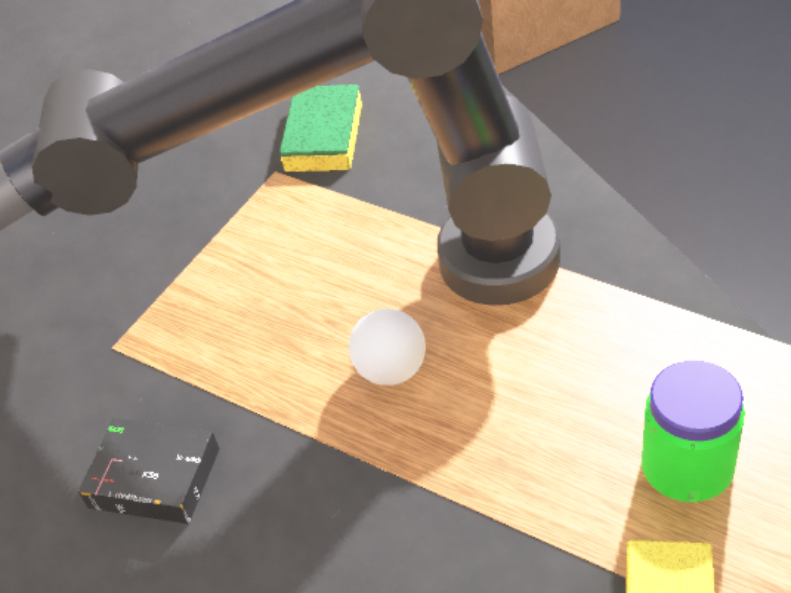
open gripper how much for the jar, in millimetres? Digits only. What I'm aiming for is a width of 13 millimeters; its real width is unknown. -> 71
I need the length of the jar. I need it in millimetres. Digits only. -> 111
